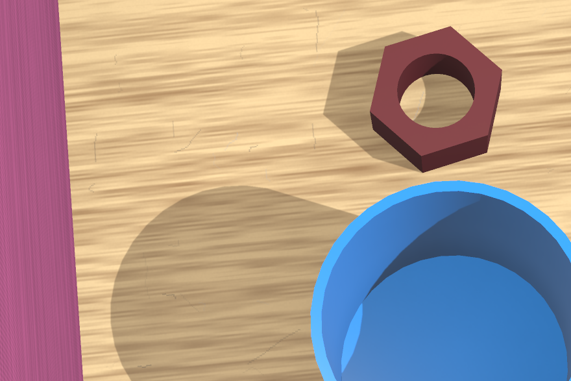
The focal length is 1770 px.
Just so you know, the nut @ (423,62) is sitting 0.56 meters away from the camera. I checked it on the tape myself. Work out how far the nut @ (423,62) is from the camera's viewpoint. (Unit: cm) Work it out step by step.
Depth = 56.0 cm, as given
There's nothing to calculate: the depth is 56.0 cm.
